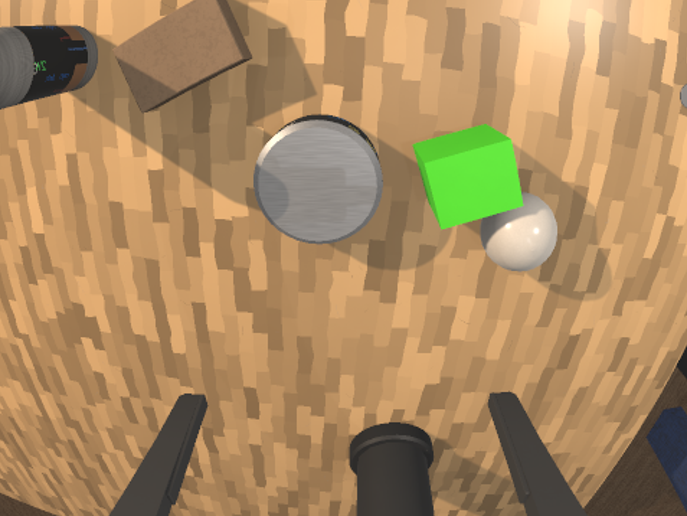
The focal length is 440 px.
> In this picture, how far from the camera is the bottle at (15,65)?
182 millimeters
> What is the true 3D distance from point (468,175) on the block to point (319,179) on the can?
94 millimeters
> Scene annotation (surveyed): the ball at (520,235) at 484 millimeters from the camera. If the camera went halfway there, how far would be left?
242 millimeters
